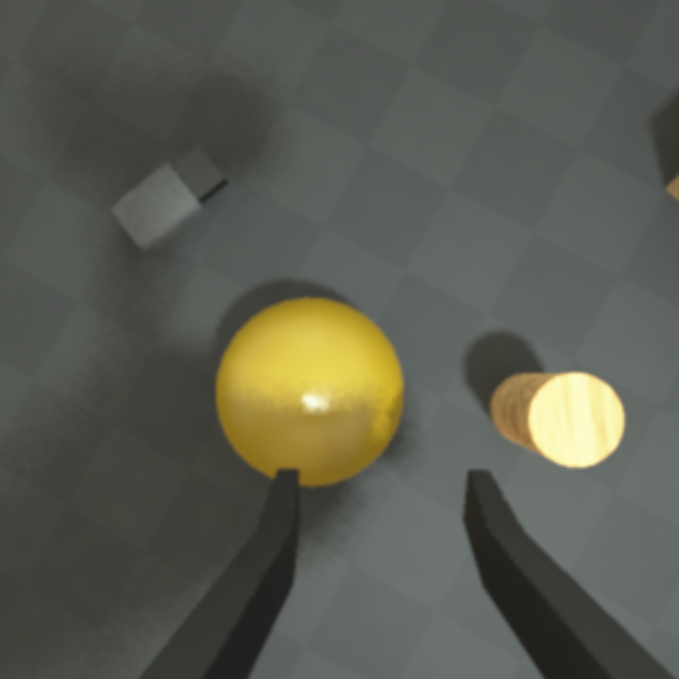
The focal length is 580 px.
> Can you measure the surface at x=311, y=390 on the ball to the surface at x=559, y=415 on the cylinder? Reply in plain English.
Around 7.7 cm.
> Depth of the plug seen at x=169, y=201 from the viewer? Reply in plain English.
I'd say 23.7 cm.
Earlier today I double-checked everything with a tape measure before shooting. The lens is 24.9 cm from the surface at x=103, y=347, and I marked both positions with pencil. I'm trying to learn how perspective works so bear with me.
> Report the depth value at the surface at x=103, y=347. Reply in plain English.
24.9 cm.
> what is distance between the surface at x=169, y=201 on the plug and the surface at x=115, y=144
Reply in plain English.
Straight line: 4.4 cm.
